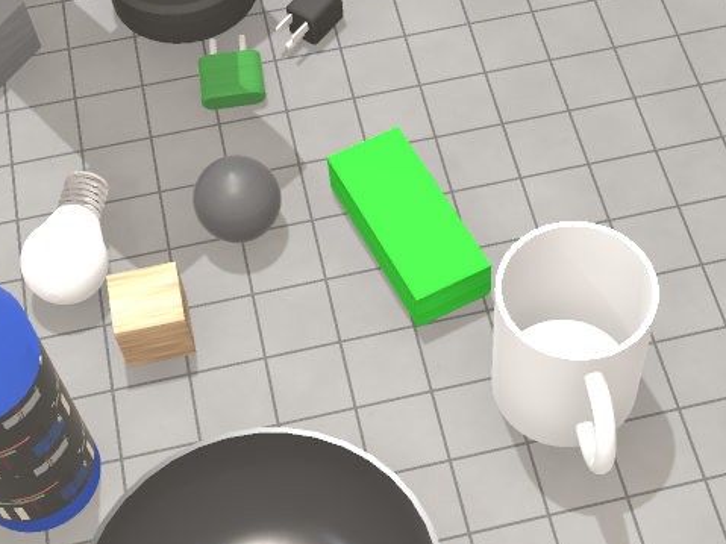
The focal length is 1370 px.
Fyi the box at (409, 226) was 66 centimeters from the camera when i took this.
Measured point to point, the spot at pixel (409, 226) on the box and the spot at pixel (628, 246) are 12.1 centimeters apart.
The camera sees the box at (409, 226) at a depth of 66 centimeters.
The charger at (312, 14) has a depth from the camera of 74.4 centimeters.
